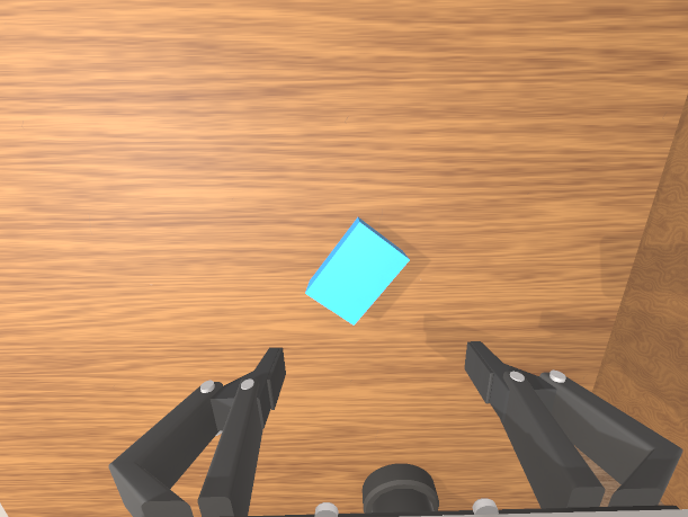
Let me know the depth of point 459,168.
About 20.3 cm

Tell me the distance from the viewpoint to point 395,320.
About 24.6 cm

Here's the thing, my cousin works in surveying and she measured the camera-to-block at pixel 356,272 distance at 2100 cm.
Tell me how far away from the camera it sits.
2100 cm can't be right. It looks like about 20.2 cm.

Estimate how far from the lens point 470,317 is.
About 24.4 cm

